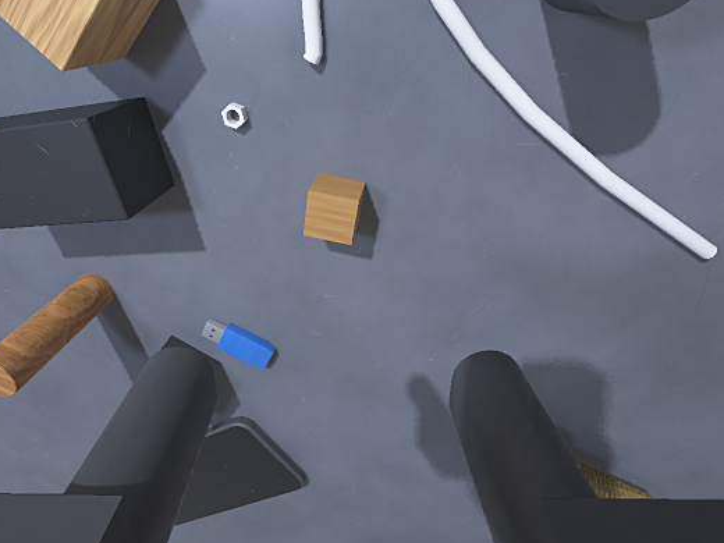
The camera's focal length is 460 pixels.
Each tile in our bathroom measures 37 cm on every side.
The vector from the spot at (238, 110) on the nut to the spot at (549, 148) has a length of 13.6 cm.
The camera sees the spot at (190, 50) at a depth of 19.2 cm.
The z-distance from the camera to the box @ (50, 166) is 18.3 cm.
